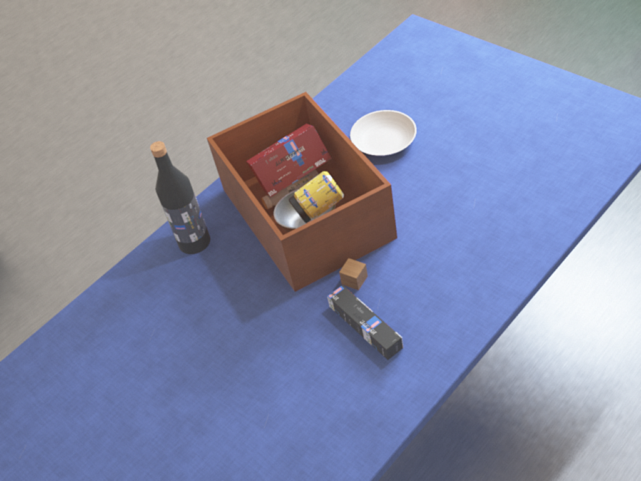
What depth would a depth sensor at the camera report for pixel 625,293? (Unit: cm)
~247 cm
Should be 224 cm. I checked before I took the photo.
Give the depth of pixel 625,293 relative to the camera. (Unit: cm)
224 cm
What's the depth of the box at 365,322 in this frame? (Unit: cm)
~156 cm
